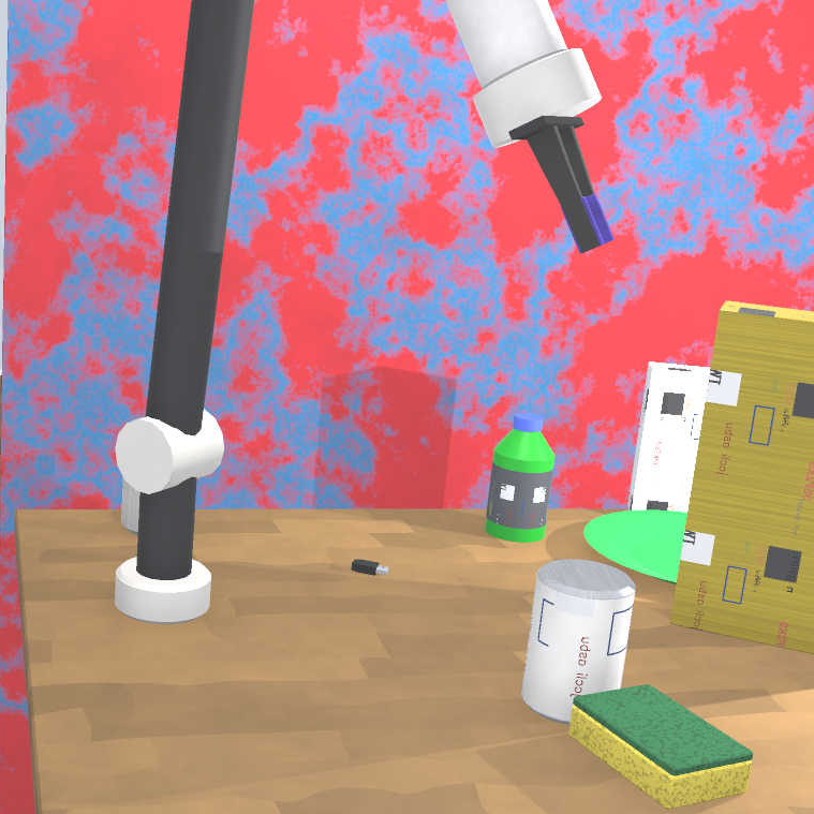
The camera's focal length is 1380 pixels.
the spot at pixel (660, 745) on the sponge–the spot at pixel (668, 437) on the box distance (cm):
61
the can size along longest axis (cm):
12.4
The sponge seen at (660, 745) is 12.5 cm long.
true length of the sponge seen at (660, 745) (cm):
12.5
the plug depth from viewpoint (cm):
132.4
